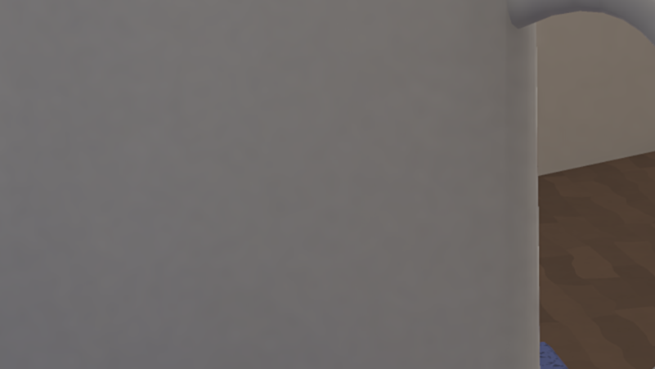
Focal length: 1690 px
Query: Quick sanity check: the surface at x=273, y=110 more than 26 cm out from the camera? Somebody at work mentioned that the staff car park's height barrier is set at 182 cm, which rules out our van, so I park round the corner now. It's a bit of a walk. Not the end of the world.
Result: no
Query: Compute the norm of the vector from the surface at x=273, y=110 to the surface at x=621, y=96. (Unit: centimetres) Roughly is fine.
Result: approx. 345 cm
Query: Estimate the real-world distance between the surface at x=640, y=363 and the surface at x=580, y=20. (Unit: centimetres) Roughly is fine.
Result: approx. 129 cm
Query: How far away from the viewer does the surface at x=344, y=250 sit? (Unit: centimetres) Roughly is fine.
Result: approx. 23 cm
